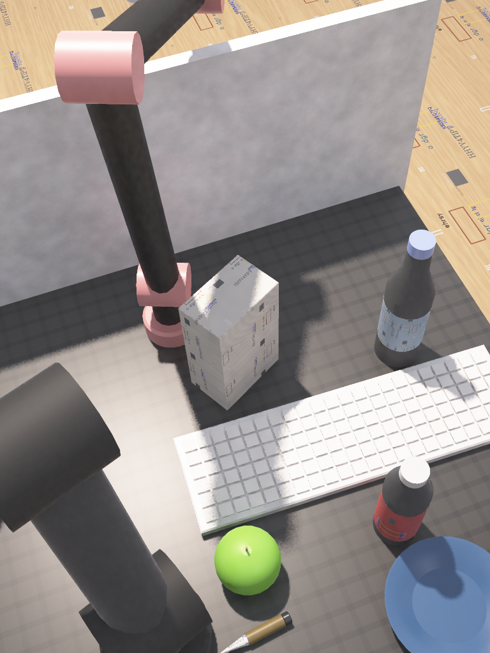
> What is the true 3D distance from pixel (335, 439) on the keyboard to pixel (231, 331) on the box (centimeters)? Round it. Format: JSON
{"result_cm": 21}
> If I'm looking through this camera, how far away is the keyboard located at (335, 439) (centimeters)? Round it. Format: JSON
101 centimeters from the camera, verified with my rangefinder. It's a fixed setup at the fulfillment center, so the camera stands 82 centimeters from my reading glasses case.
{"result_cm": 101}
